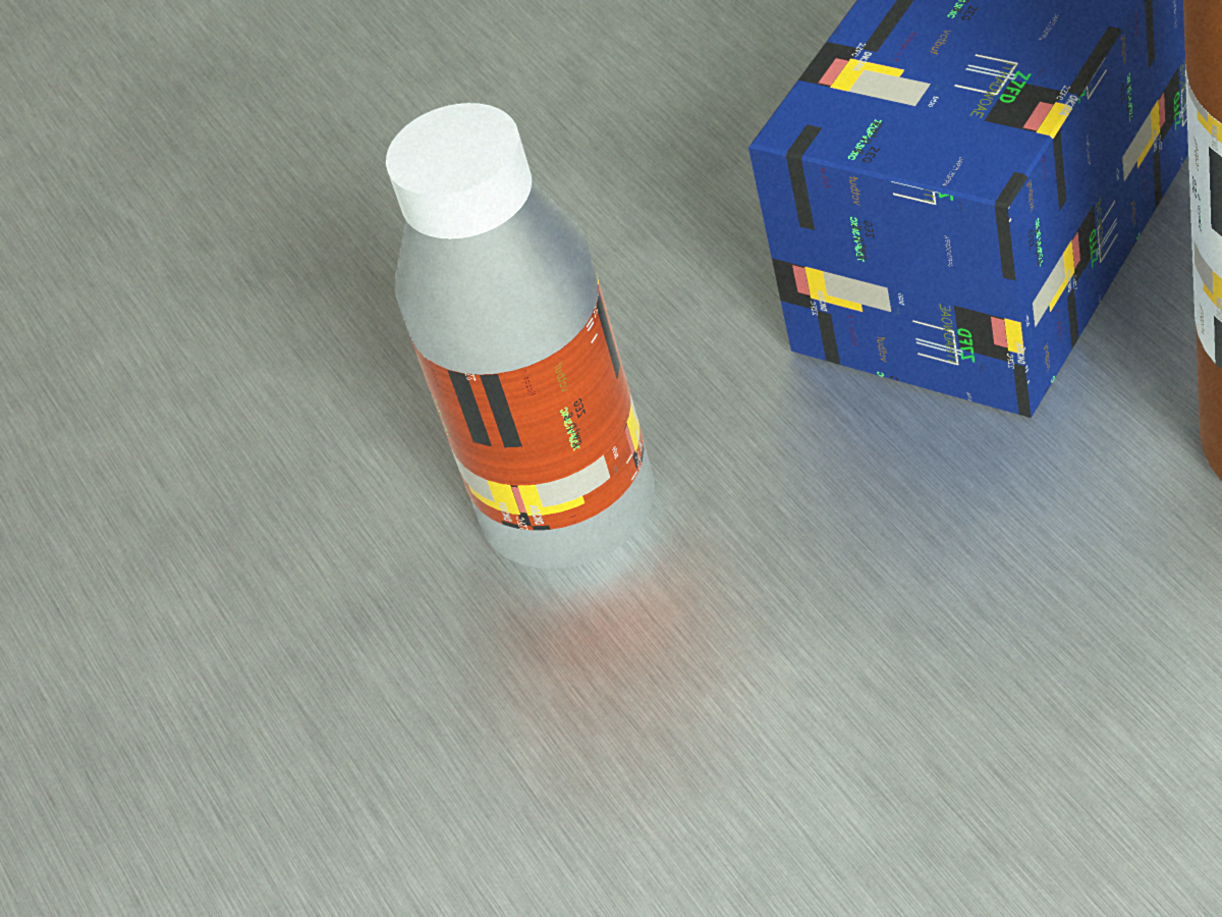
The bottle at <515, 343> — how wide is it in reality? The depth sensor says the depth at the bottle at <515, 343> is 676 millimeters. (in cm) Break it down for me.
Depth = 67.6 cm (as stated)
Opposite edges: (421, 366), (604, 304)
Apparent size = sqrt((604 - 421)^2 + (366 - 304)^2) = 193 px
Focal length: about 2470 px
True size = depth * apparent size / focal length = 67.6 * 193 / 2470 = 5.3 cm
